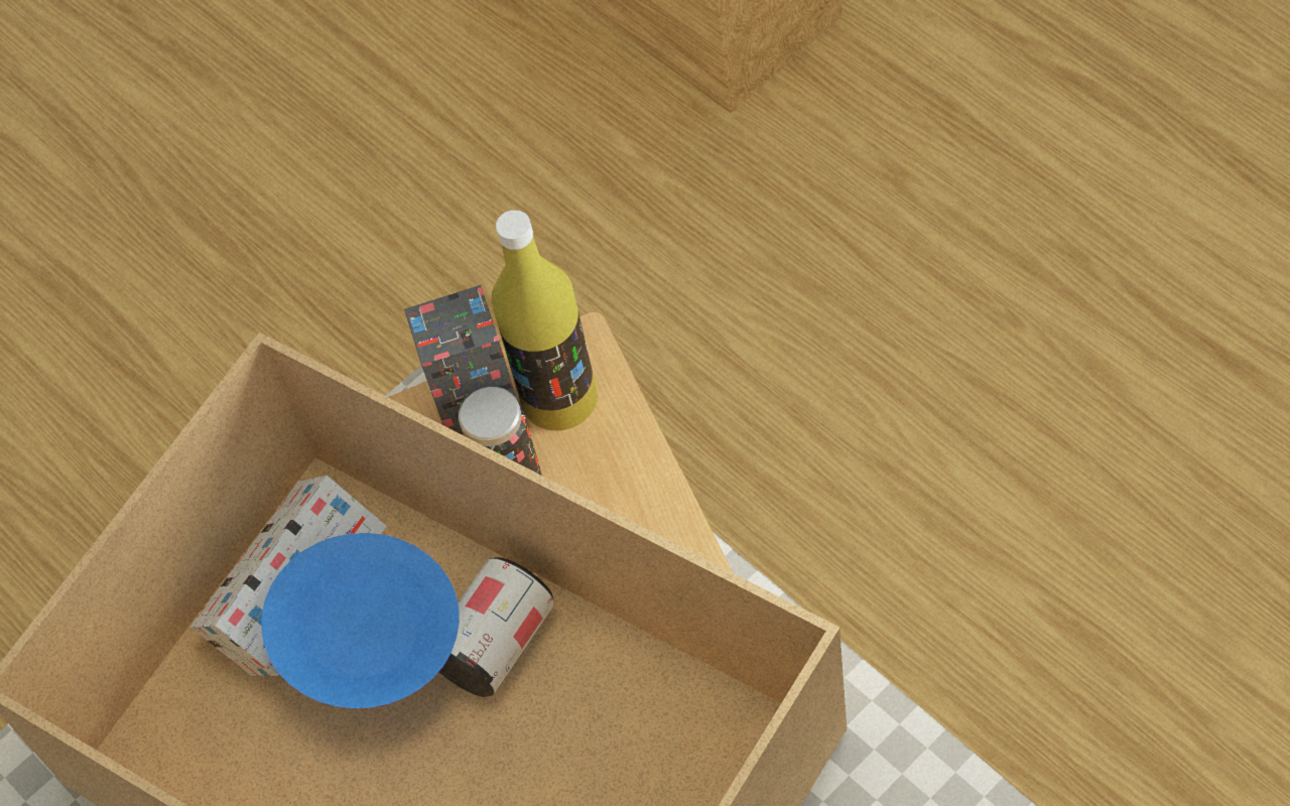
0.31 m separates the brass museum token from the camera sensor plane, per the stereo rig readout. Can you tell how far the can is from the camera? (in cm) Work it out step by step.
Real span ≈ 7.0 cm
Edge pixels: (458, 605), (523, 648)
Span in the image = √((523 - 458)² + (648 - 605)²) = 78 px
Focal length ≈ 2300 px
Distance from the camera = focal length · real span / span in the image = 2300 · 7.0 / 78 = 206.4 cm
